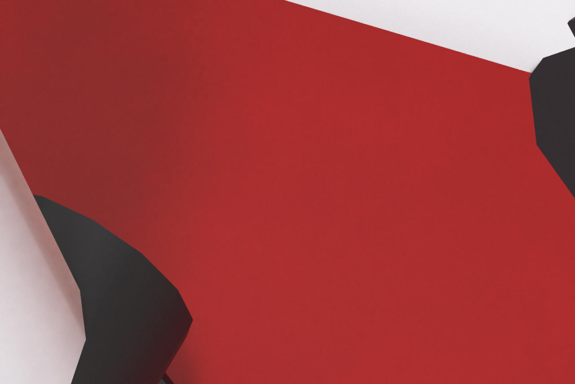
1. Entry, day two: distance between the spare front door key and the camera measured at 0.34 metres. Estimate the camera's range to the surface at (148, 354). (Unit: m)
0.576
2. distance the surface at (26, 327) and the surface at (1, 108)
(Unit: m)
0.331
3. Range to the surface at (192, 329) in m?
0.741
